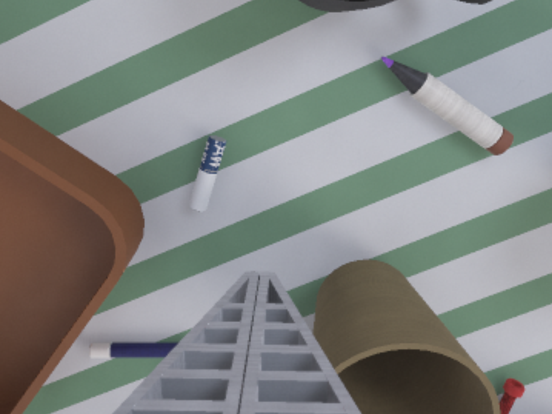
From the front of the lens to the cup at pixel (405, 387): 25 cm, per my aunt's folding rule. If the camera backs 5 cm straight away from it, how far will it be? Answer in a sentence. That would be 30 cm.
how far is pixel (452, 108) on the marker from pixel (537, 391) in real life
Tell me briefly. 18.5 cm
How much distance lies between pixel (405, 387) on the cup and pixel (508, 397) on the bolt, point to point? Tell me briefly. 8.3 cm
